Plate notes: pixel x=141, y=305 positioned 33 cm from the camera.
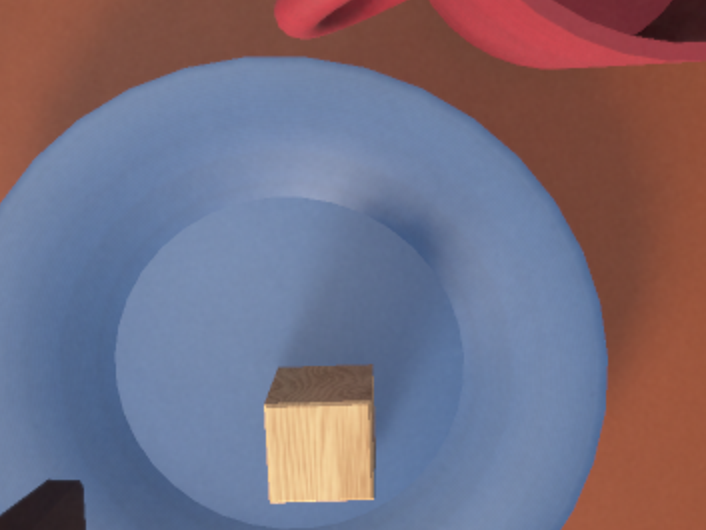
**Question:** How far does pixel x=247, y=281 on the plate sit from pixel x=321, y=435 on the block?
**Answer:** approx. 7.1 cm

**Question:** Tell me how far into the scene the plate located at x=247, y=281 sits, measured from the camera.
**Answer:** approx. 32.6 cm

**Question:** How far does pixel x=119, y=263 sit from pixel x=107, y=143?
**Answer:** approx. 5.1 cm

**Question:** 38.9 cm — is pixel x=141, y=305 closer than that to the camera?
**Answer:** yes

